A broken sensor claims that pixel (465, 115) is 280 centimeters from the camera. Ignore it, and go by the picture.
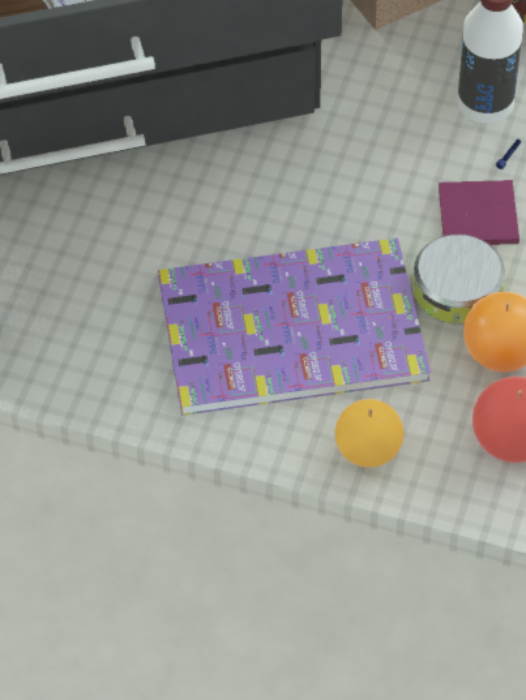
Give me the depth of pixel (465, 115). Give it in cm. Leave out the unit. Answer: 231
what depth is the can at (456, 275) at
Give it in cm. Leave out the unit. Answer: 215
